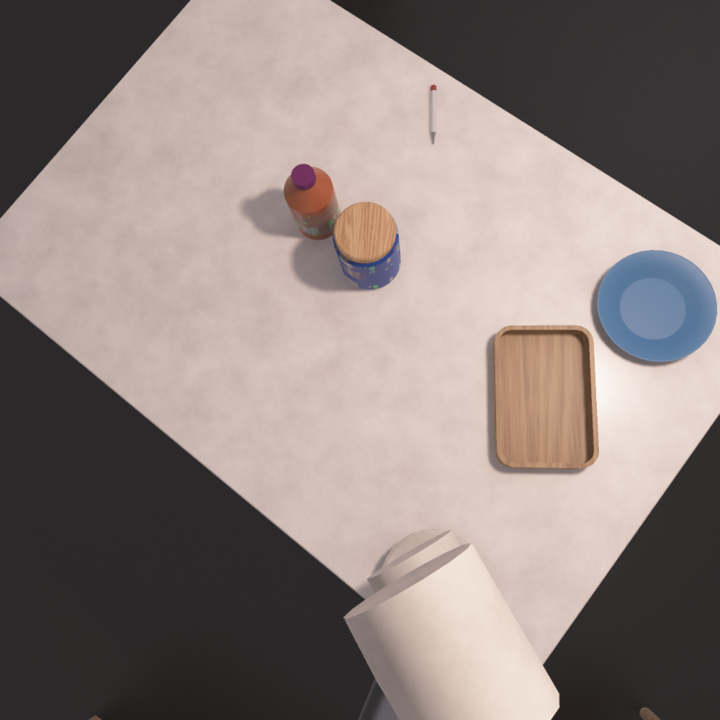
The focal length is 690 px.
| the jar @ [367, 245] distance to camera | 85.8 cm |
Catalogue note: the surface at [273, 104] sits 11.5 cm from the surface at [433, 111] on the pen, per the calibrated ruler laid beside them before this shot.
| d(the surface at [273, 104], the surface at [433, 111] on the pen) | 11.5 cm |
